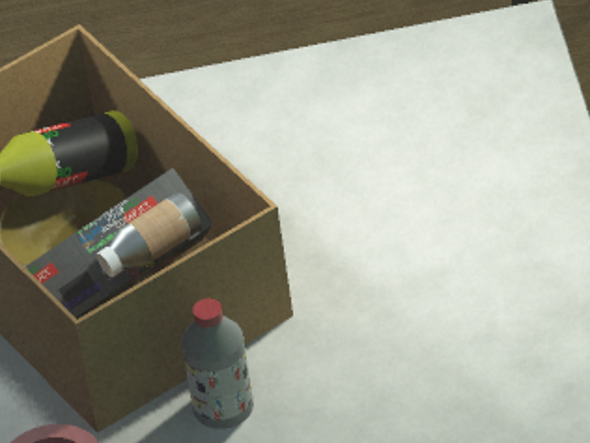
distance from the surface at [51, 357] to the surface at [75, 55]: 1.3 ft
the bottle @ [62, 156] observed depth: 15.8 ft
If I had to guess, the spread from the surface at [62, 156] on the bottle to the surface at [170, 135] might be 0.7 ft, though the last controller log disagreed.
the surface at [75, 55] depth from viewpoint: 16.1 ft
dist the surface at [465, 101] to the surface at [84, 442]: 2.2 ft
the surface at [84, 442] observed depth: 15.2 ft
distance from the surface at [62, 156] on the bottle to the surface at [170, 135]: 0.4 ft
